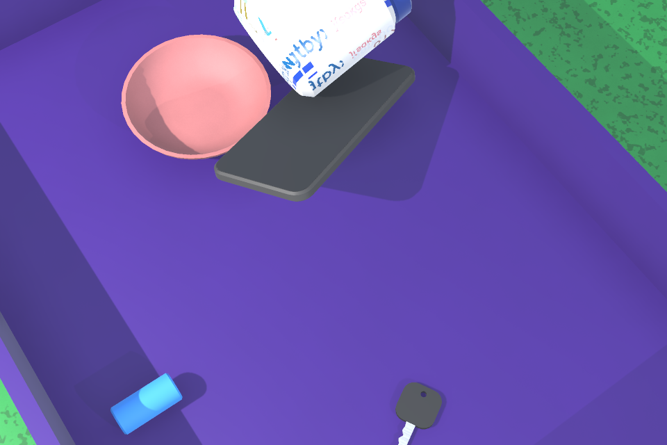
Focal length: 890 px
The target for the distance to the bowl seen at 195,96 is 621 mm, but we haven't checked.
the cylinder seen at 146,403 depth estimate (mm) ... 552
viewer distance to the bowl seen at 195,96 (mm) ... 673
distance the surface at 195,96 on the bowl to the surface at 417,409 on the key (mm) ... 287
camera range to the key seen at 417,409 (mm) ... 570
